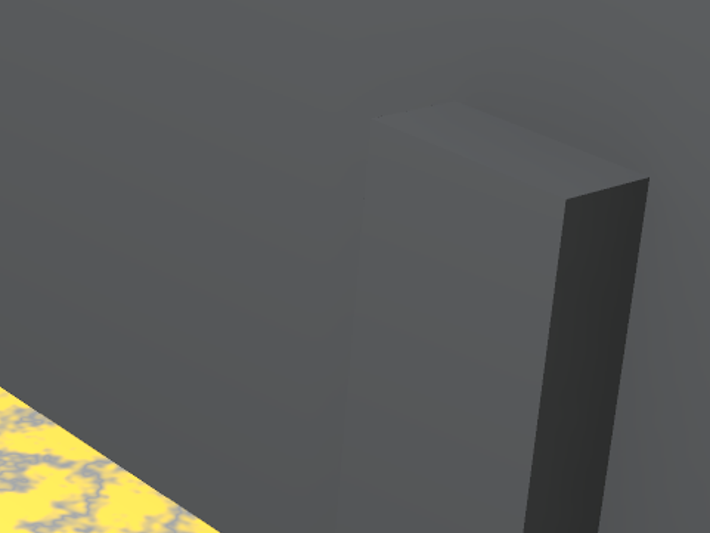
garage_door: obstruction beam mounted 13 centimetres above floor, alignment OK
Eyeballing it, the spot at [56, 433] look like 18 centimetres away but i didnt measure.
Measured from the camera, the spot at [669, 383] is 40.4 centimetres away.
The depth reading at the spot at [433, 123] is 41.5 centimetres.
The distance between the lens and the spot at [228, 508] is 52.8 centimetres.
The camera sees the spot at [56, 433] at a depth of 87.5 centimetres.
